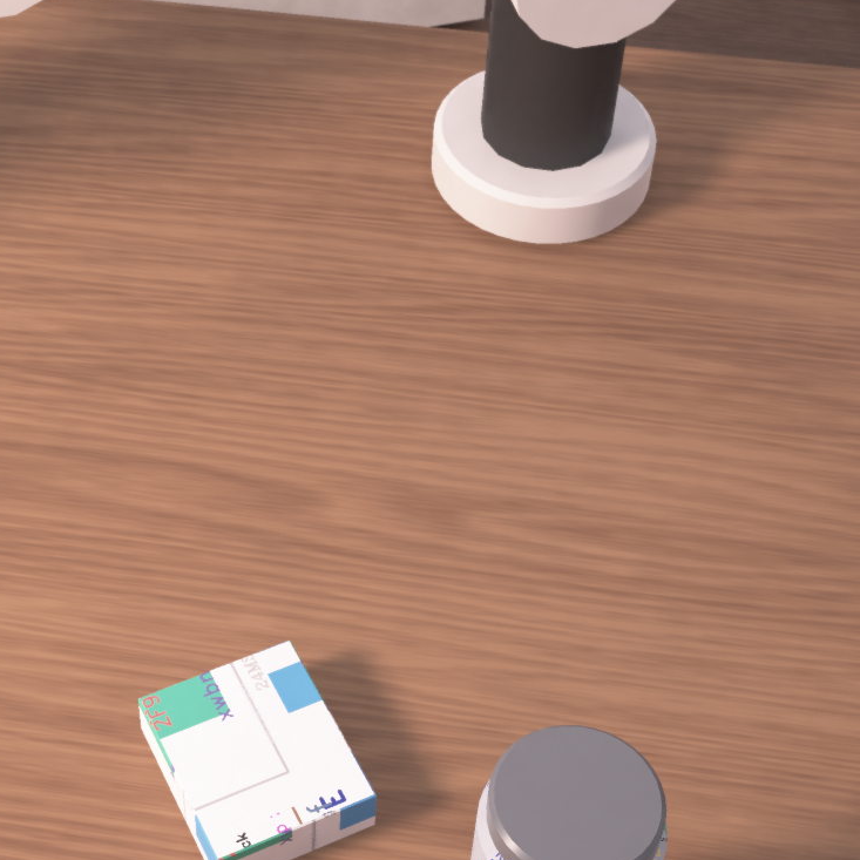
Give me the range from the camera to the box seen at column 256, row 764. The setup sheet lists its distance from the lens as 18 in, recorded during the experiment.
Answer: 18 in
